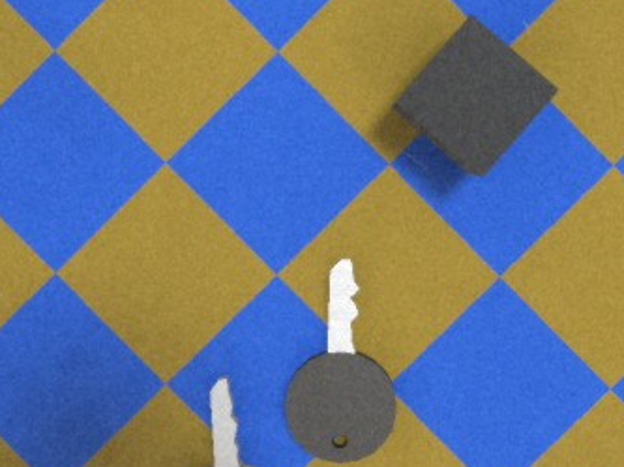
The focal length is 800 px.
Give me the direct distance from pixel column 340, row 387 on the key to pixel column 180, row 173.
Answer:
6.7 centimeters
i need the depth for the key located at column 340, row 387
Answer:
20.3 centimeters
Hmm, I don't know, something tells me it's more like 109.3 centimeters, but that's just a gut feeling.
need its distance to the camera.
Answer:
20.3 centimeters
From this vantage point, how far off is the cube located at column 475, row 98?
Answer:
17.1 centimeters
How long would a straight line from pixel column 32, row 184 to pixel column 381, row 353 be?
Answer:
9.8 centimeters
